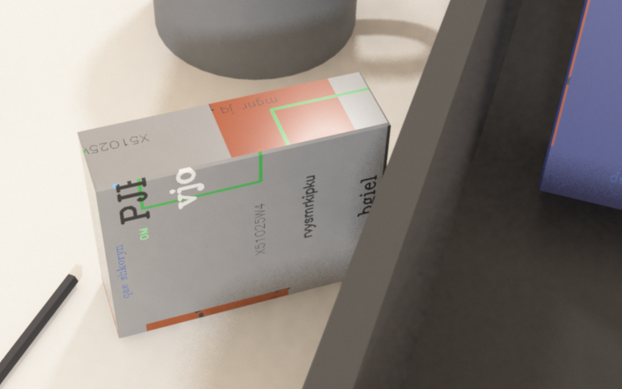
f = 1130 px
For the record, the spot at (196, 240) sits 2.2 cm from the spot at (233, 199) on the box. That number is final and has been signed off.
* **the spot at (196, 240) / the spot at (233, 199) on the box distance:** 2.2 cm
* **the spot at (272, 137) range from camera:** 39.6 cm
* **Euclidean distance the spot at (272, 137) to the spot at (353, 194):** 4.4 cm
